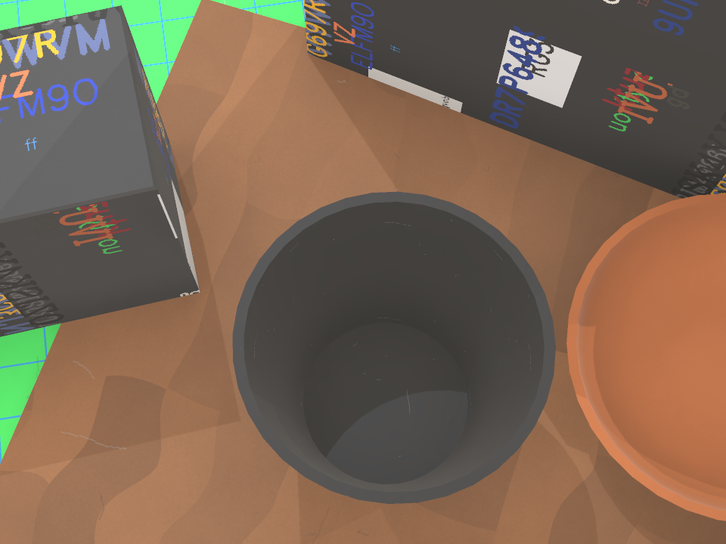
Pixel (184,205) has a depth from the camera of 39.9 cm.
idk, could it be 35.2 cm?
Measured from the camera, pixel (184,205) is 39.9 cm away.
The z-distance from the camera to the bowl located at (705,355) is 37.9 cm.
